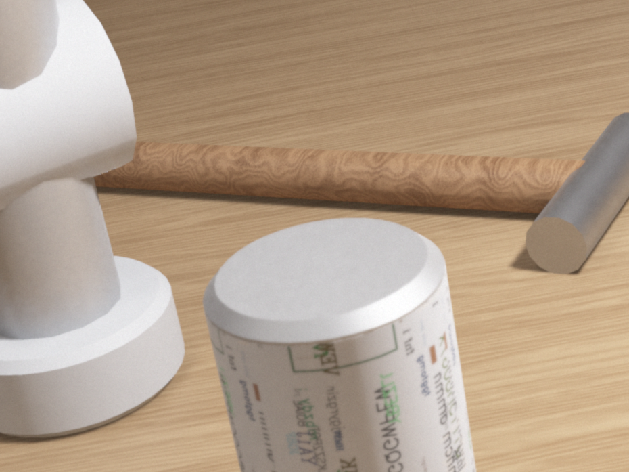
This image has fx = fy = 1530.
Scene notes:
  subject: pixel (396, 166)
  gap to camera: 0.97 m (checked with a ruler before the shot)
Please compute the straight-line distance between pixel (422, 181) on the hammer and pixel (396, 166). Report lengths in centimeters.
Approximately 2.1 cm.
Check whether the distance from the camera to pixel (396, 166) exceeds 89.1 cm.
Yep.
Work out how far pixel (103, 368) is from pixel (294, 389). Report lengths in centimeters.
Approximately 28 cm.
